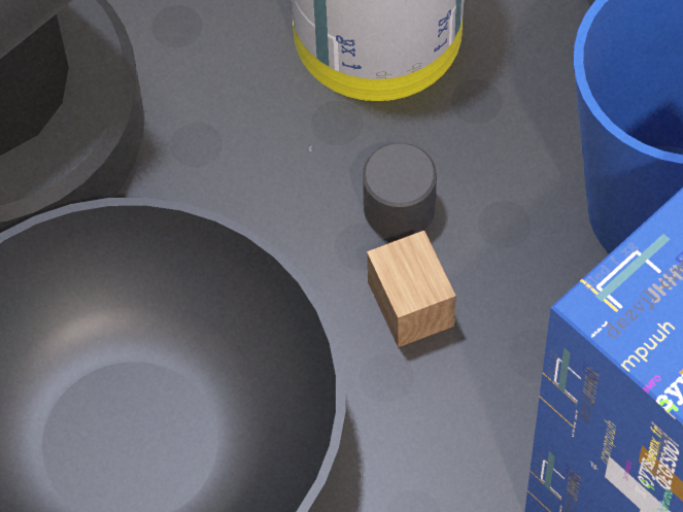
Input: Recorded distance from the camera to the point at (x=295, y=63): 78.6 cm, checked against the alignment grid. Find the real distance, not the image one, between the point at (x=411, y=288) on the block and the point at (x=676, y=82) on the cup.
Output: approx. 10.4 cm
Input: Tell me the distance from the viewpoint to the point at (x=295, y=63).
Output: 78.6 cm
